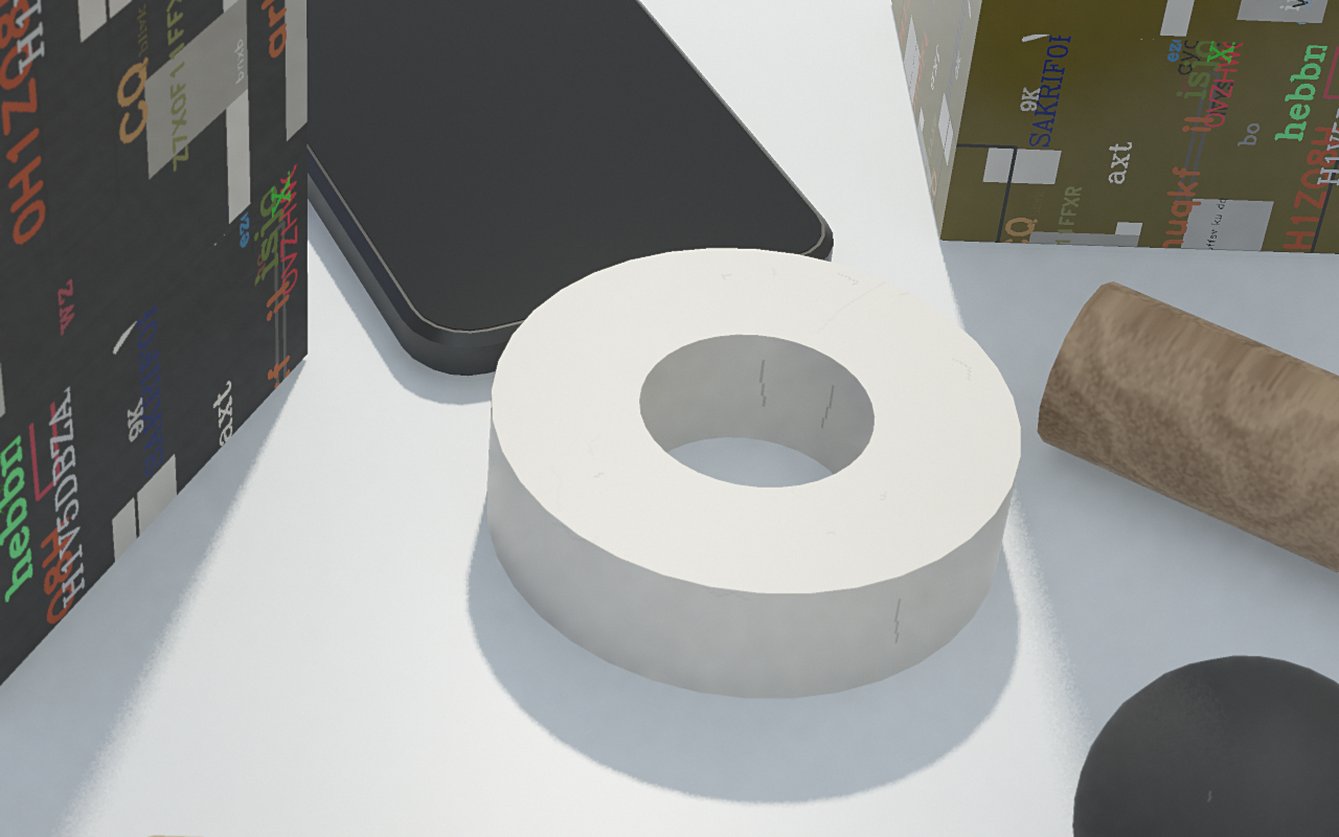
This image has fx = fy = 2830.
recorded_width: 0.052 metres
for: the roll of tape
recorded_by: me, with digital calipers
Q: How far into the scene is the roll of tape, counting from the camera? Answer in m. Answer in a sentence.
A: The depth is 0.272 metres.
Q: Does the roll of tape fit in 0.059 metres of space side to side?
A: Yes
